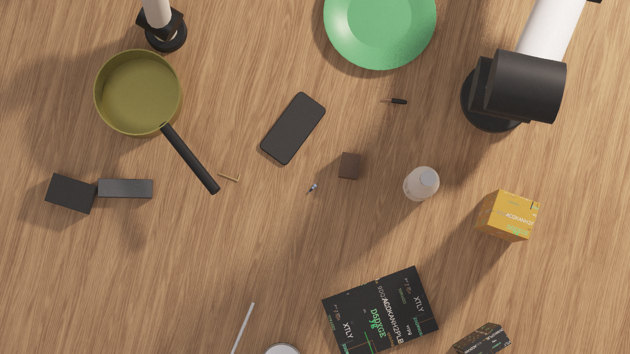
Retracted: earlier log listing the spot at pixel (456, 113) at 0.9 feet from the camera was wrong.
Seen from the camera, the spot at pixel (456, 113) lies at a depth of 9.3 feet.
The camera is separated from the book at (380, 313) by 9.1 feet.
